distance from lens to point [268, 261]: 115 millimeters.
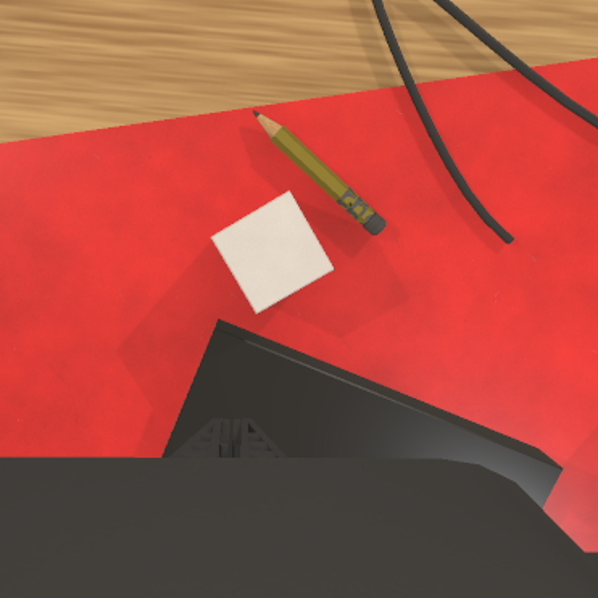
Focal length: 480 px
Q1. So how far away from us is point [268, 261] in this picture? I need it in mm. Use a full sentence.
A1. The z-distance from the camera to point [268, 261] is 115 millimeters.

